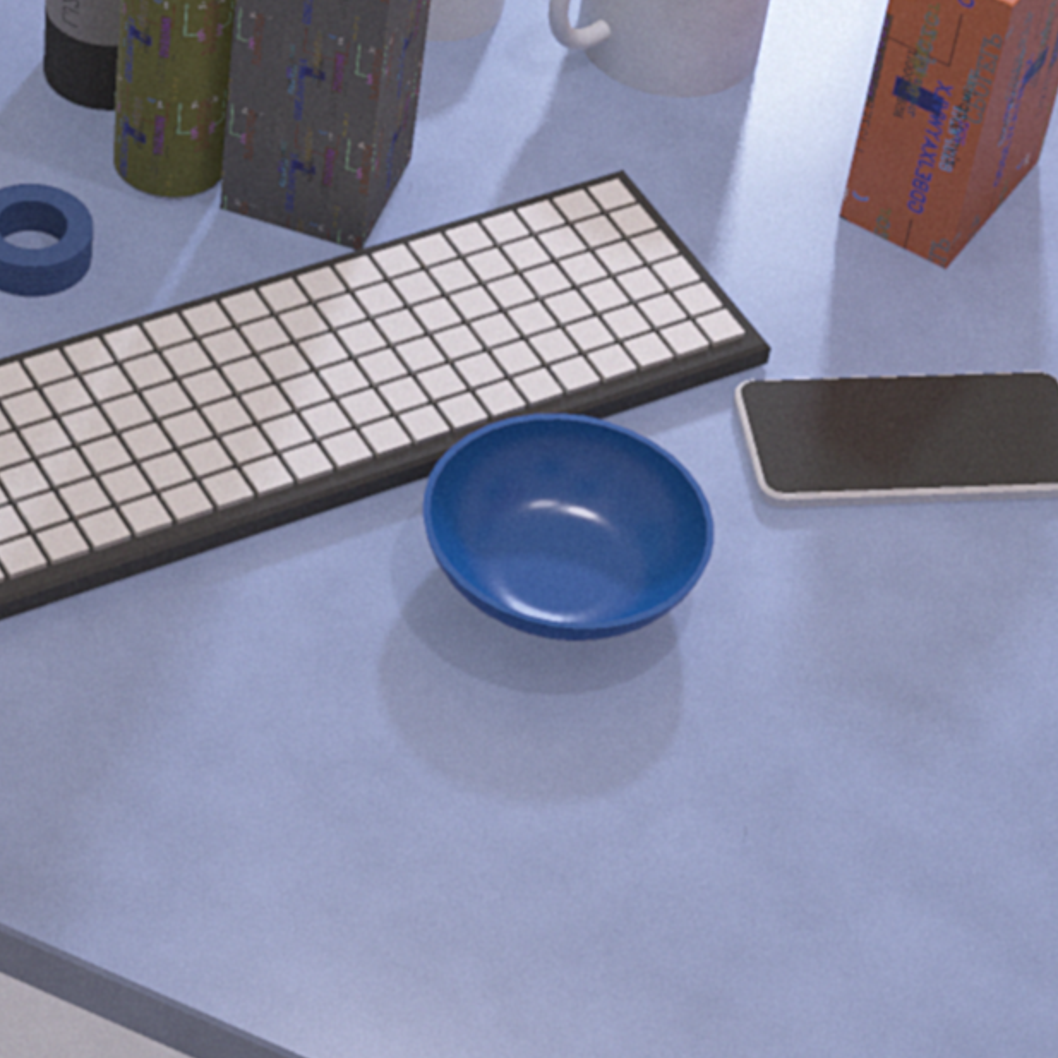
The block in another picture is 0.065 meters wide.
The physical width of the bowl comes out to 0.12 meters.
